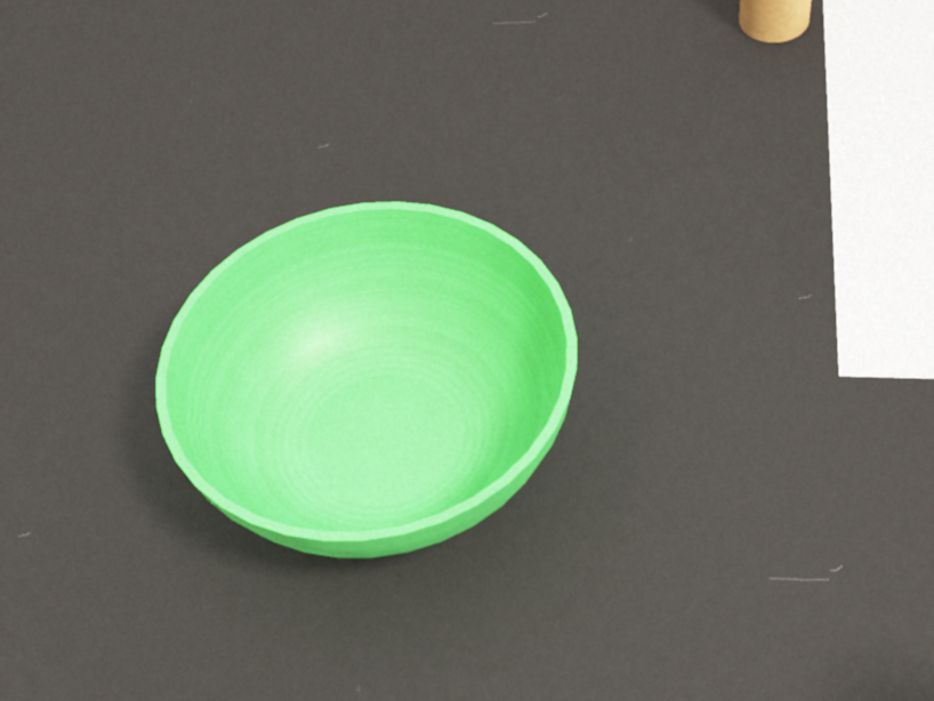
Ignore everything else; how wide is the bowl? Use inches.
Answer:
5.1 in
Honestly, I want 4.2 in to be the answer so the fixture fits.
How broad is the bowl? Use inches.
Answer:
5.1 in
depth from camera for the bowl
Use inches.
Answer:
21 in
